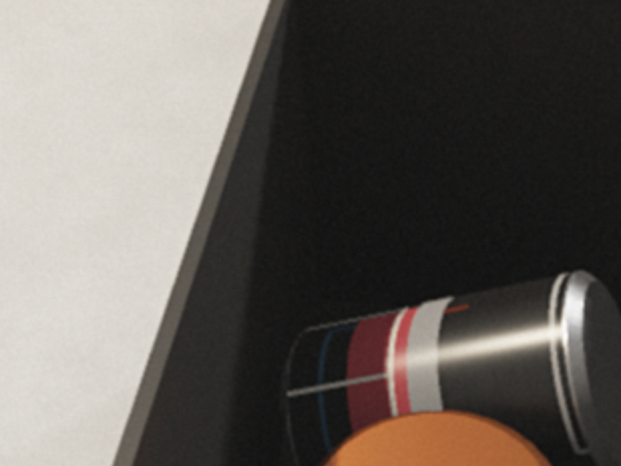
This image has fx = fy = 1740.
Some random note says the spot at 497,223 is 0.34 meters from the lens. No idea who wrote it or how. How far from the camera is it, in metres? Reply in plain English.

Around 0.691 meters.

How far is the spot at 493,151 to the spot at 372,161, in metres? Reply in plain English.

~0.048 meters

